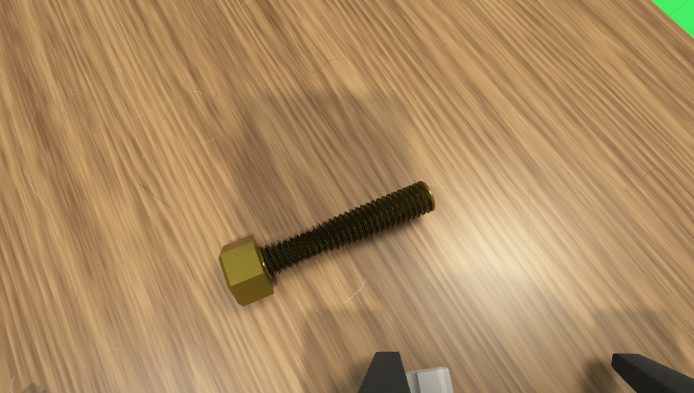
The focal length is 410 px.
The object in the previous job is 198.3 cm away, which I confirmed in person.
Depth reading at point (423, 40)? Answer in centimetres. Point (423, 40) is at a depth of 15.1 centimetres.
